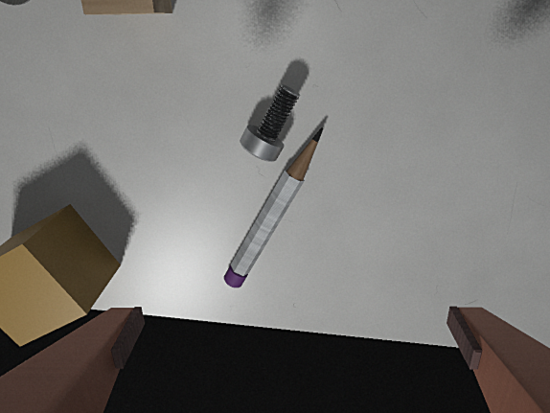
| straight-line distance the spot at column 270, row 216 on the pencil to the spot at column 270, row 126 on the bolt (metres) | 0.04 |
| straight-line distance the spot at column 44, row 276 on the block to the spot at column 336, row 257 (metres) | 0.14 |
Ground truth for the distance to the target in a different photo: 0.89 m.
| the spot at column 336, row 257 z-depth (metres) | 0.22 |
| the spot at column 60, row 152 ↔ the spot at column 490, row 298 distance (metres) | 0.24 |
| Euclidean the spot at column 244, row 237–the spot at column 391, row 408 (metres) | 0.51 |
